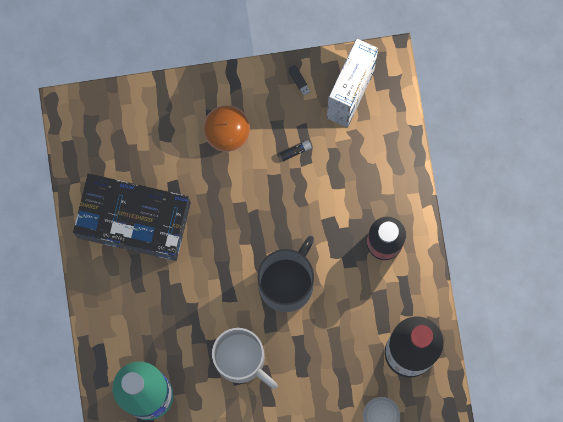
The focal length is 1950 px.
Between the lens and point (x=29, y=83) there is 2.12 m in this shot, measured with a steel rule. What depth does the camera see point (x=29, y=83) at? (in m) 2.12 m
